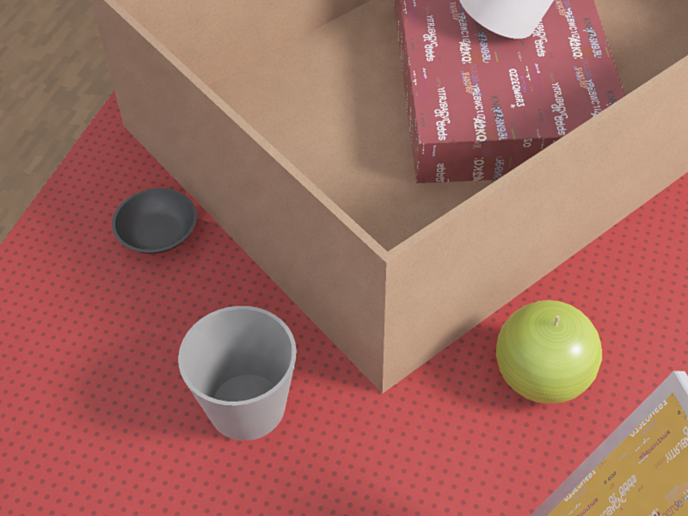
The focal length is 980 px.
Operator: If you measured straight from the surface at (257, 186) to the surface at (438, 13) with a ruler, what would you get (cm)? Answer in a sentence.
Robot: The Euclidean distance from the surface at (257, 186) to the surface at (438, 13) measures 33.9 cm.
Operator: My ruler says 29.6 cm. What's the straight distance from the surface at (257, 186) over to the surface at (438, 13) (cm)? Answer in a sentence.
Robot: A string stretched from the surface at (257, 186) to the surface at (438, 13) would measure 29.6 cm.
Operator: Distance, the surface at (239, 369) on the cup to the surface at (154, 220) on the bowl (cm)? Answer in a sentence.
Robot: As the crow flies, the surface at (239, 369) on the cup to the surface at (154, 220) on the bowl is 16.4 cm.
